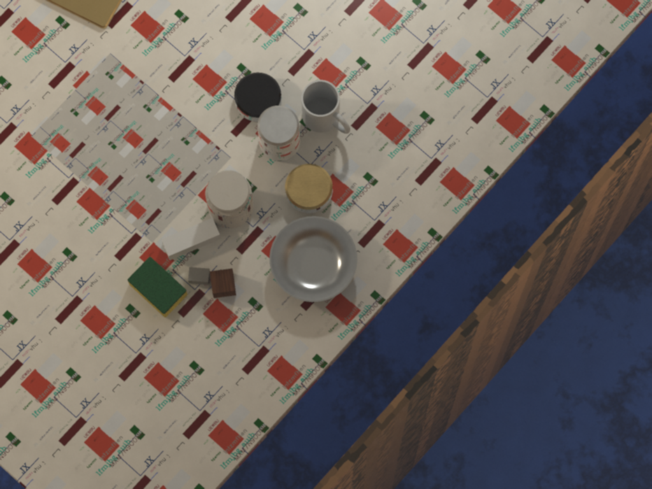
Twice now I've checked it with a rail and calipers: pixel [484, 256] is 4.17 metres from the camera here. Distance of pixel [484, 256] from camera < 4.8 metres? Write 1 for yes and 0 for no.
1

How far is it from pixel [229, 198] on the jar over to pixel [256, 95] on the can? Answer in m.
0.2 metres

